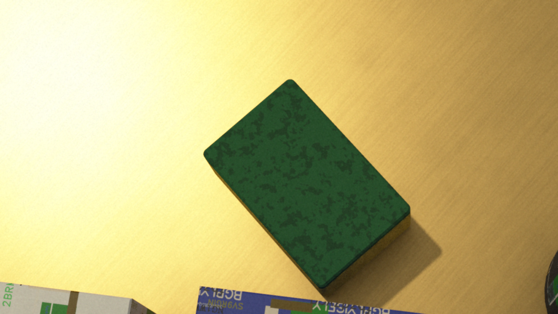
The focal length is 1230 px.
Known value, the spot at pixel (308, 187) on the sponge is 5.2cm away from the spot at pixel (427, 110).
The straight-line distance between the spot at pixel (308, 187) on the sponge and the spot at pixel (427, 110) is 5.2cm.
